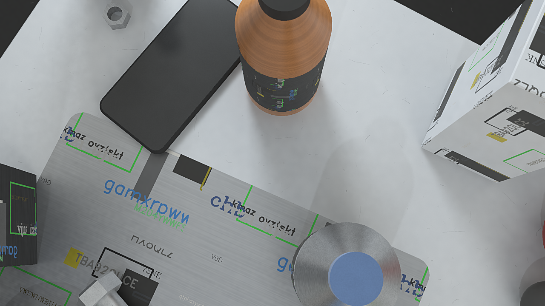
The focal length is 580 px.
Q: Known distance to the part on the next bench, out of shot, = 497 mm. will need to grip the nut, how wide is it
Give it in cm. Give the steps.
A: Depth ≈ 48.8 cm
Endpoints: (107, 23), (125, 8)
Span in the image = √((125 - 107)² + (23 - 8)²) = 23 px
True span = depth · span in the image / focal length = 48.8 · 23 / 580 = 1.9 cm
